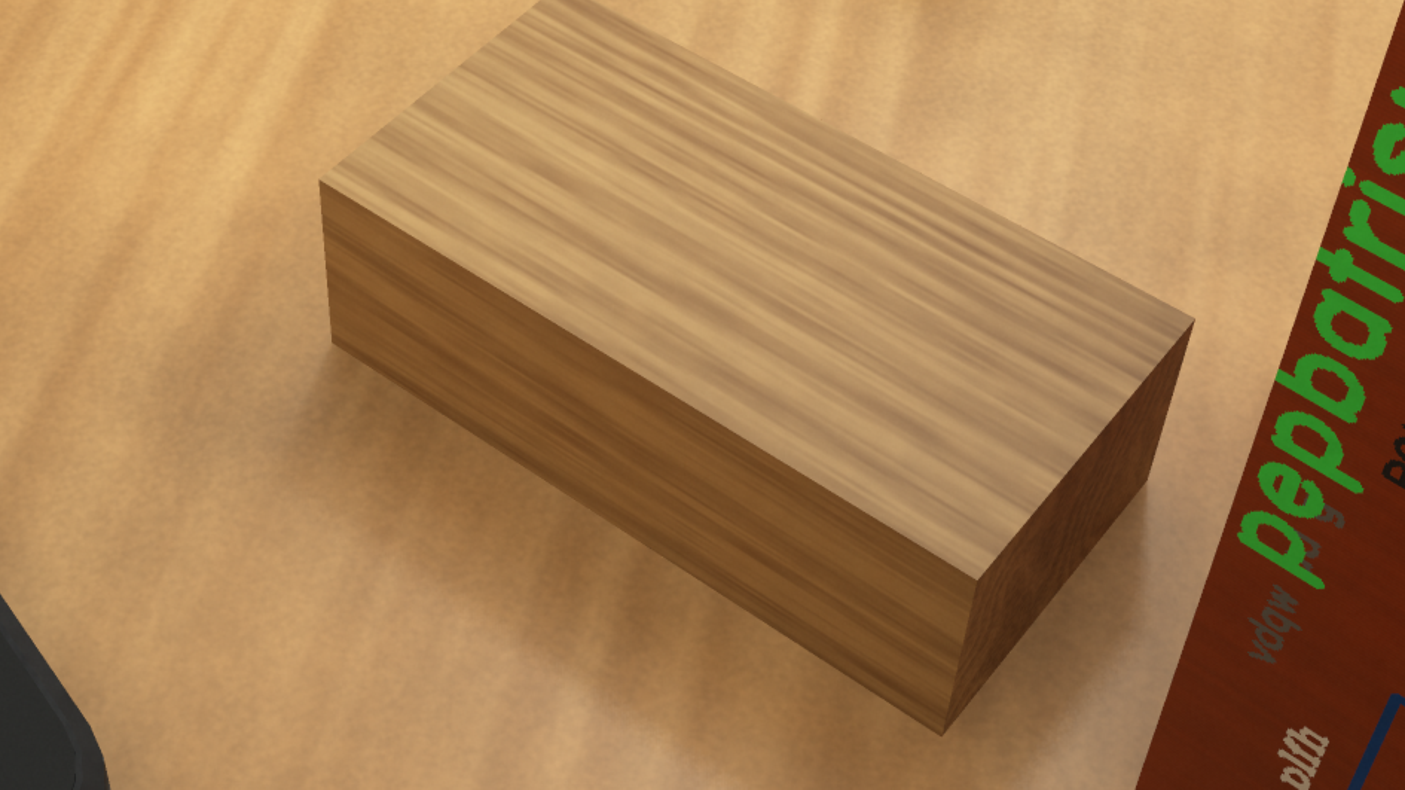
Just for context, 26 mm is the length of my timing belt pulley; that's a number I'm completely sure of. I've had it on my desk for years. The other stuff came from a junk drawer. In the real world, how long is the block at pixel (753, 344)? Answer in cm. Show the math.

Distance from the camera ≈ 21.3 cm
Edges: (412, 103), (1095, 545)
Size in the image = √((1095 - 412)² + (545 - 103)²) = 814 px
Focal length ≈ 2450 px
True size = distance from the camera · size in the image / focal length = 21.3 · 814 / 2450 = 7.1 cm
